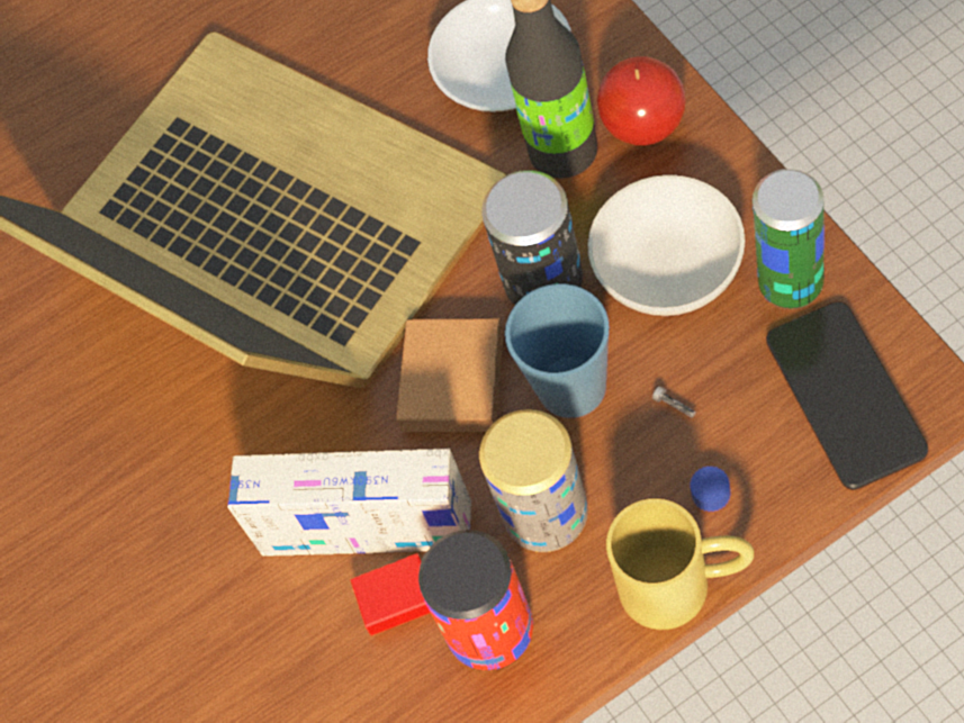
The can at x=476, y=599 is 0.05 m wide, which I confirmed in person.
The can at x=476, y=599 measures 0.05 m across.
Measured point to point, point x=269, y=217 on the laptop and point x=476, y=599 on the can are 0.35 m apart.
